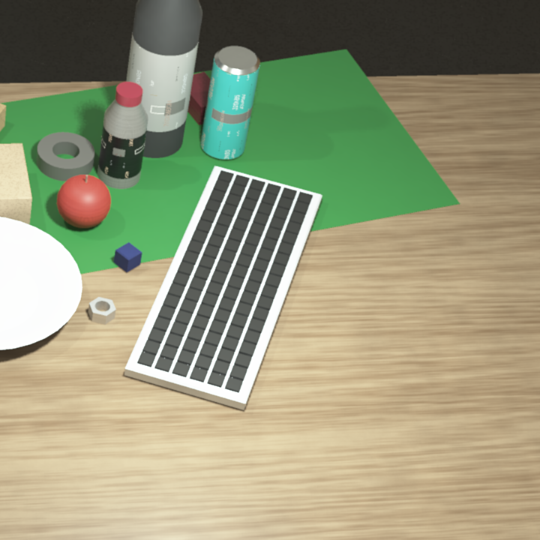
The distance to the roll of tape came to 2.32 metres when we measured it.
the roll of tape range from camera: 2.32 metres
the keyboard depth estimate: 2.15 metres
